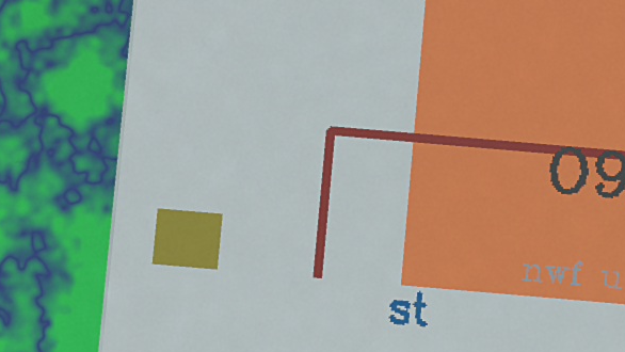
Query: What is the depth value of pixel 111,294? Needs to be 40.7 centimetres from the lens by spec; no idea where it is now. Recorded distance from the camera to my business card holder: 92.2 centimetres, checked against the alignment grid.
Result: The range from the camera to pixel 111,294 is 42.2 centimetres.
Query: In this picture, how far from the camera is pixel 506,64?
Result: Along the camera's viewing axis, pixel 506,64 is 42.3 centimetres out.
